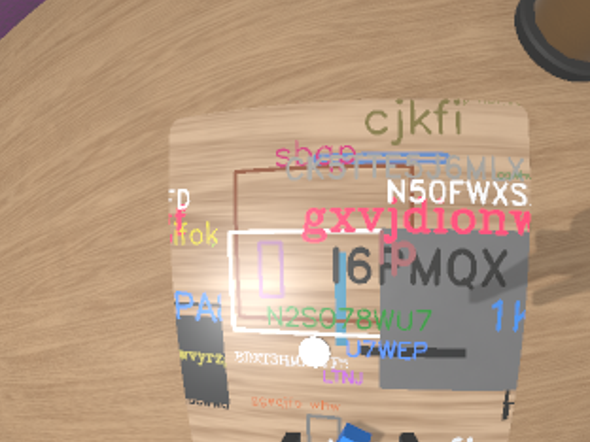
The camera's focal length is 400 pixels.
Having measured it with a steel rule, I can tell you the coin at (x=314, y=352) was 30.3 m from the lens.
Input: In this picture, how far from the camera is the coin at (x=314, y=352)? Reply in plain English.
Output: Roughly 30.3 cm. The 30.3 m figure must have the wrong number or unit.
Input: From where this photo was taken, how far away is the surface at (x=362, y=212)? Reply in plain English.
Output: It's 29.4 cm away.
